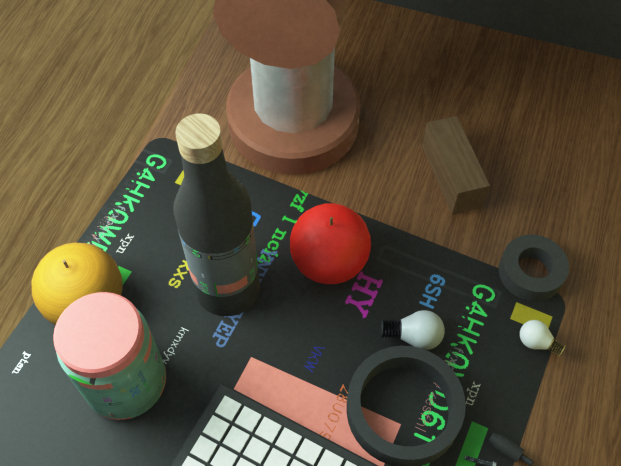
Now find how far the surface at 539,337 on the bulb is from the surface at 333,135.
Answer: Straight line: 0.272m.
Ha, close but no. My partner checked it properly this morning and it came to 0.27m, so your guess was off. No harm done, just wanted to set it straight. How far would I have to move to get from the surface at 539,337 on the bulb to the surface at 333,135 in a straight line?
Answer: Straight line: 0.27m.
